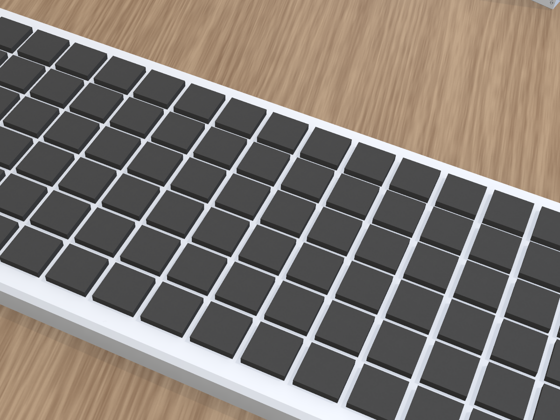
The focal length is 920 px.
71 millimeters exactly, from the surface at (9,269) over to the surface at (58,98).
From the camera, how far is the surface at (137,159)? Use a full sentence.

The surface at (137,159) sits 300 millimeters from the camera.

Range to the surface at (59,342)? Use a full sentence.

In camera coordinates, the surface at (59,342) has a depth of 272 millimeters.

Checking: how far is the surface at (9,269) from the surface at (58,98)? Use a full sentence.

The segment joining the surface at (9,269) and the surface at (58,98) has a length of 71 millimeters.

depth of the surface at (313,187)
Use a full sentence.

The camera is separated from the surface at (313,187) by 297 millimeters.

